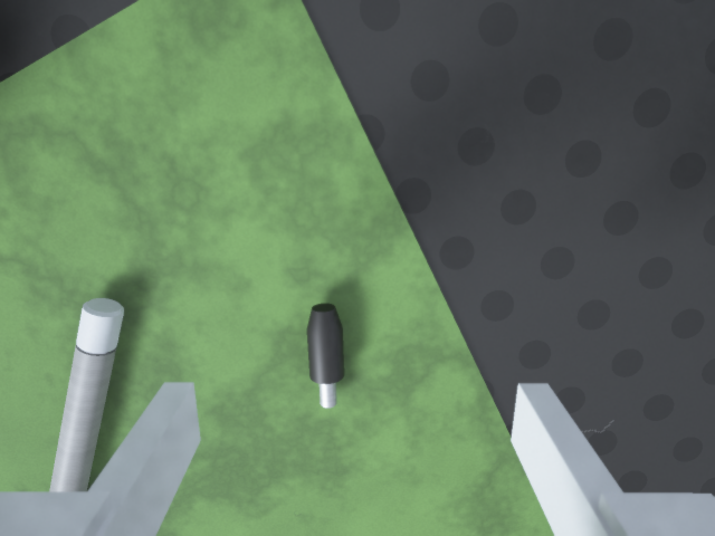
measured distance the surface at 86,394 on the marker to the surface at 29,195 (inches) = 2.4
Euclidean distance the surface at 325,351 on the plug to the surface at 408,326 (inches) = 1.1
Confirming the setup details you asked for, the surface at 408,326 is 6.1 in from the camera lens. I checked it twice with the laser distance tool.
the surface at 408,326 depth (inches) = 6.1
